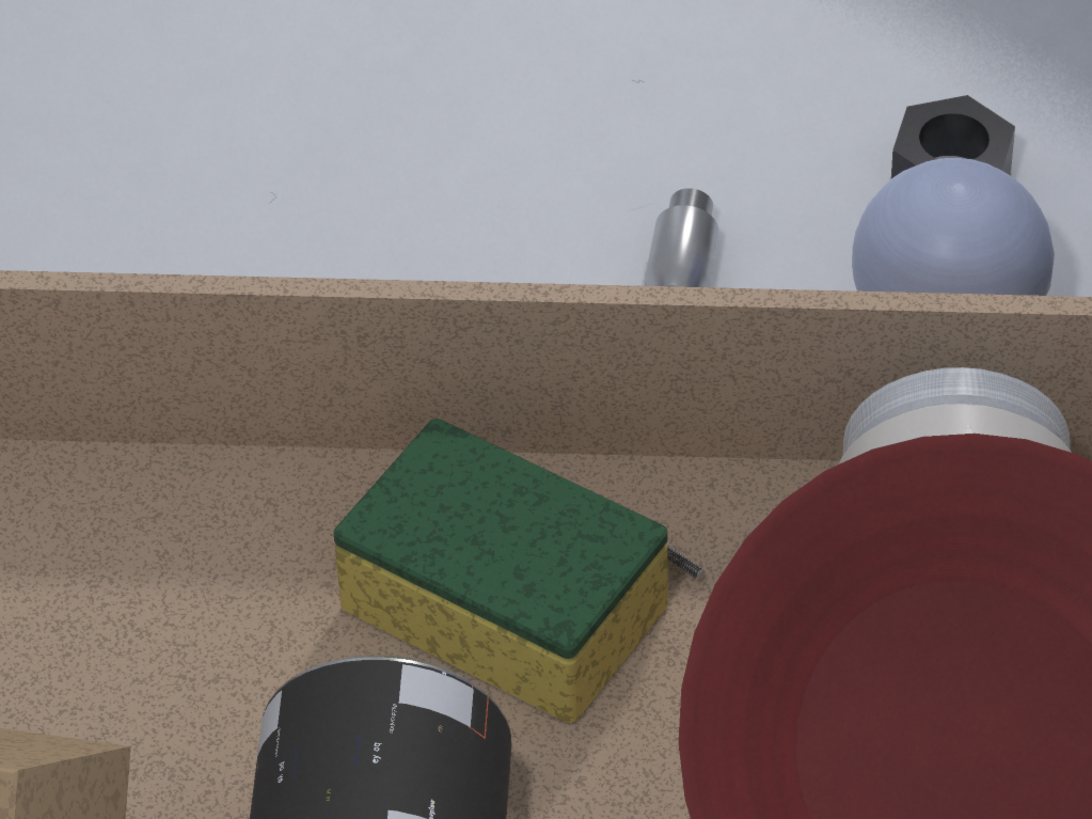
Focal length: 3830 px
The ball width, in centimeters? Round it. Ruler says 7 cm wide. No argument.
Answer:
7 cm
